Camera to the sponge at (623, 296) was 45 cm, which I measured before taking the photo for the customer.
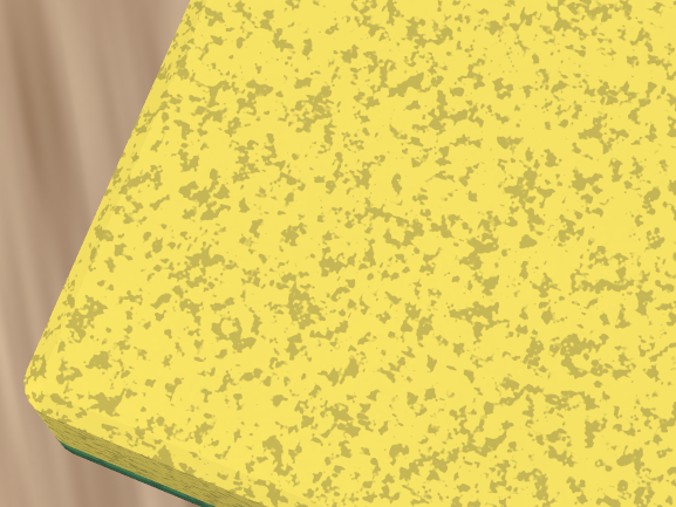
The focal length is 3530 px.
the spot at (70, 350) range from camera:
45.1 cm
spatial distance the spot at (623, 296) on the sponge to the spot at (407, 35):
4.4 cm
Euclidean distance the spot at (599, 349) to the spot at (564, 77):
3.6 cm
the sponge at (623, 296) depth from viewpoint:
45 cm
